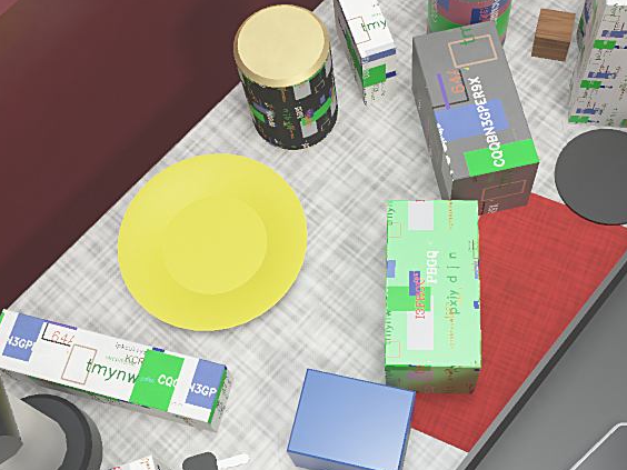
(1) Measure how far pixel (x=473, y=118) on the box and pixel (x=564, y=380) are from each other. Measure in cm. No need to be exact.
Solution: 21 centimeters
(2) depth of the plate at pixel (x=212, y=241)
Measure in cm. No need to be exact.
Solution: 79 centimeters
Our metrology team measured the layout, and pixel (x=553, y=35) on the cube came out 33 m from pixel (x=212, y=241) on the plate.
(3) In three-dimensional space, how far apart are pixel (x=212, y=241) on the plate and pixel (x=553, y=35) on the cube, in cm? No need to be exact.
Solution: It looks closer to 33 centimeters, so I'd double-check that 33 m.
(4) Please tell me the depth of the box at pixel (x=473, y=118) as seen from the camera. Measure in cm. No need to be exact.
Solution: 72 centimeters
